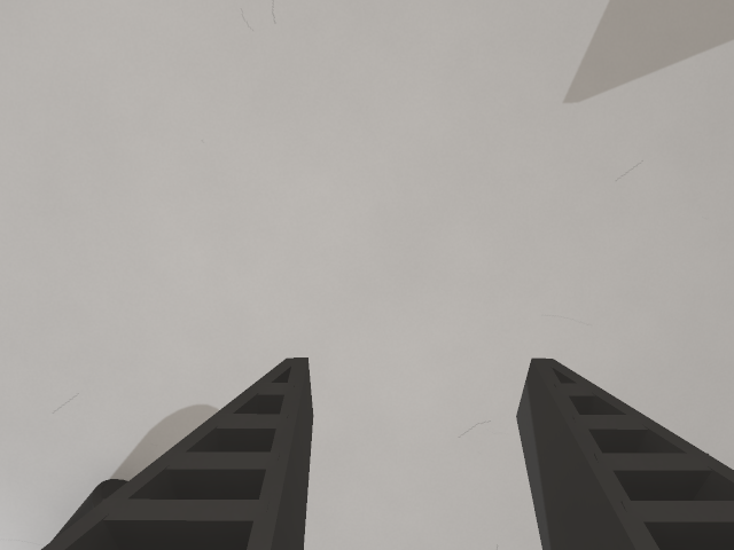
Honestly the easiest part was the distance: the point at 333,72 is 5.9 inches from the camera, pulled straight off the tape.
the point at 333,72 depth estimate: 5.9 inches
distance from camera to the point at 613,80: 6.1 inches
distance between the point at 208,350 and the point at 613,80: 5.8 inches
